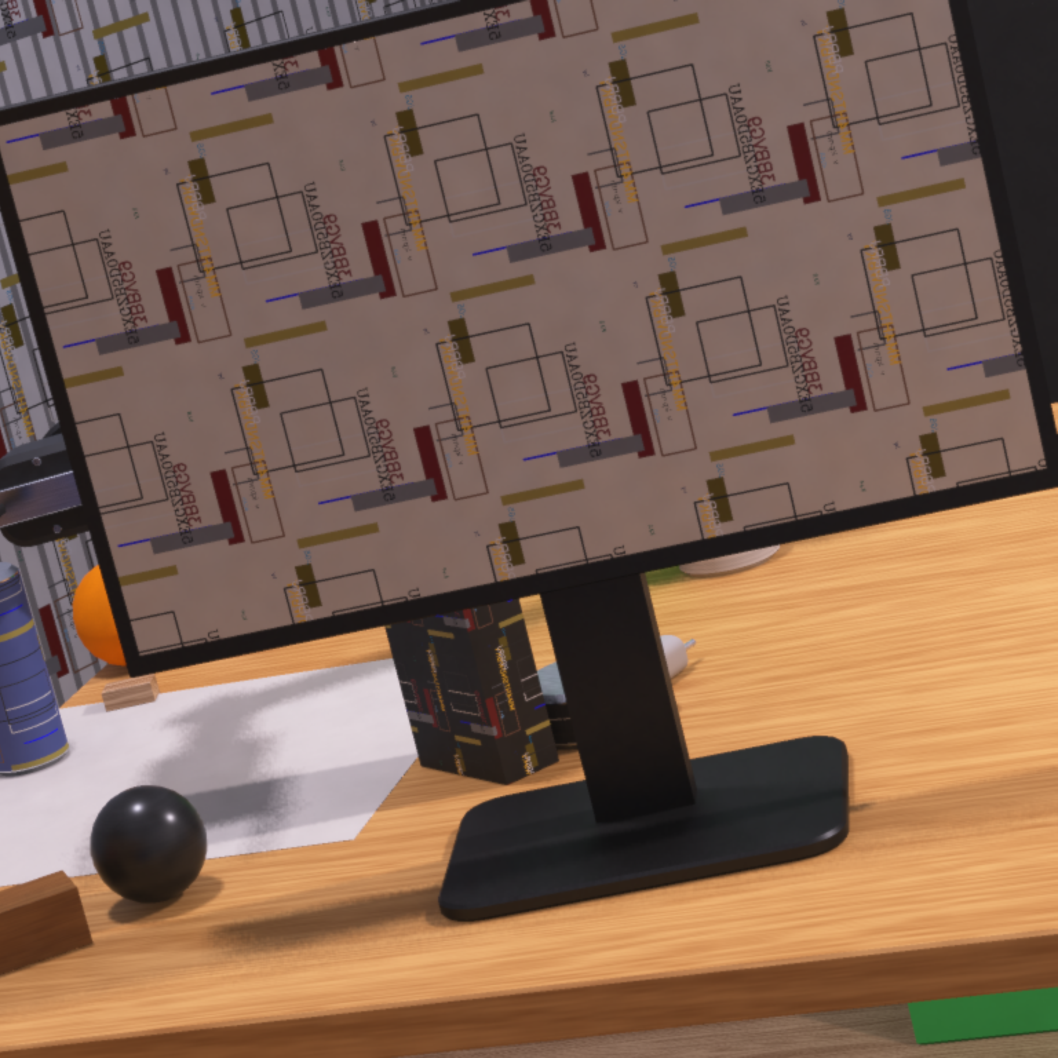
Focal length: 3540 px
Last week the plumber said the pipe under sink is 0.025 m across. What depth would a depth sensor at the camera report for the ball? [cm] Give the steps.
True size ≈ 6.5 cm
Opposite edges: (90, 844), (205, 844)
Apparent size = 205 - 90 = 115 px
Depth = focal length · true size / apparent size = 3540 · 6.5 / 115 = 200.1 cm
